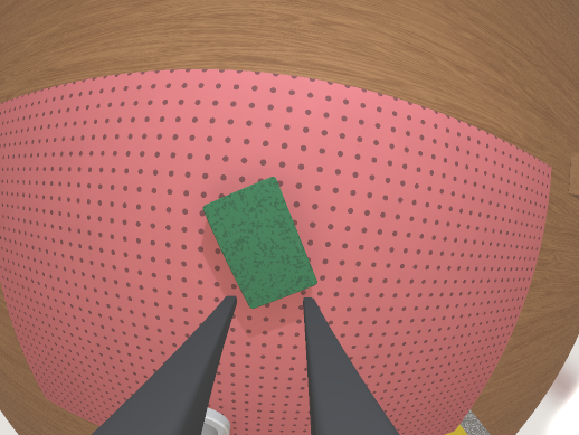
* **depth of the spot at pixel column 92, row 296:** 25.6 centimeters
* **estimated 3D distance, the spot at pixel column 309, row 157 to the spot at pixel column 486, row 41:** 177.7 centimeters
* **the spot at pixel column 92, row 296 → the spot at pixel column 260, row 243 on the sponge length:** 25.3 centimeters
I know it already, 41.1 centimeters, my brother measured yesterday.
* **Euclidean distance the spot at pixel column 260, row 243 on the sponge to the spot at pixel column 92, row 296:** 41.1 centimeters
